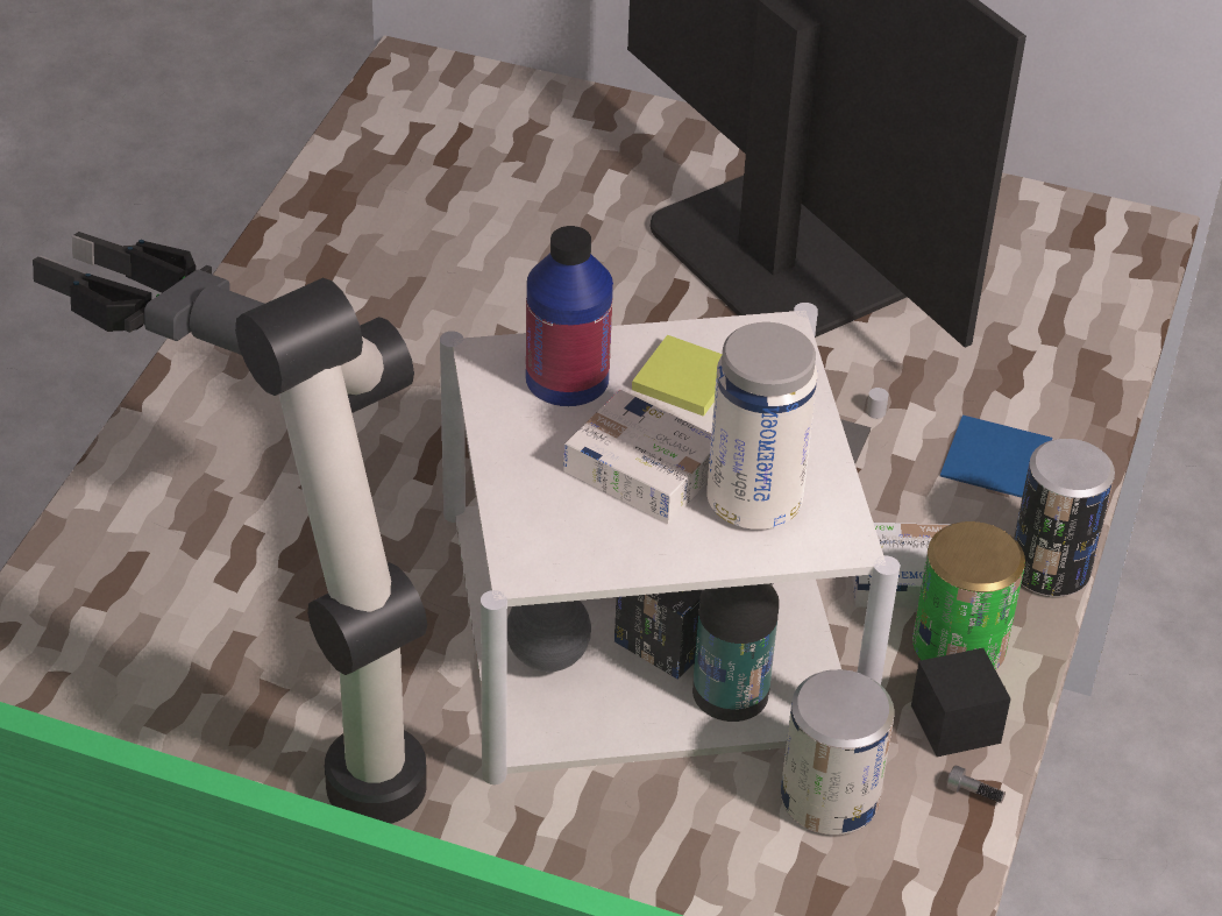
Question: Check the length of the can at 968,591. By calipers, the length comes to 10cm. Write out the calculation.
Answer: Real span ≈ 10.0 cm, as given
No estimate is needed, so the answer is 10.0 cm.
